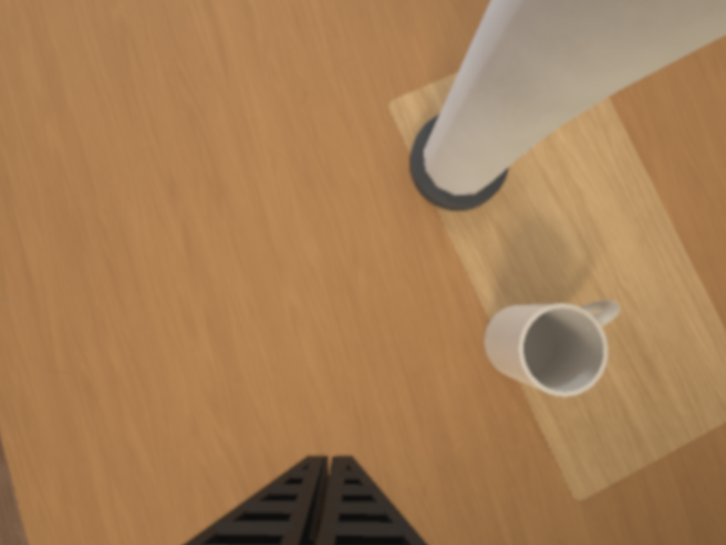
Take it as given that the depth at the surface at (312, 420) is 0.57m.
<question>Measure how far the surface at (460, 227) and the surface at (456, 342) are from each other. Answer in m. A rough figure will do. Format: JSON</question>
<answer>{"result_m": 0.14}</answer>
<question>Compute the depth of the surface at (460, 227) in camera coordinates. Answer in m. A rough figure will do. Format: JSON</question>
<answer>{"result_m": 0.59}</answer>
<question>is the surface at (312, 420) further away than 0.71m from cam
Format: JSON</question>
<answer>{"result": false}</answer>
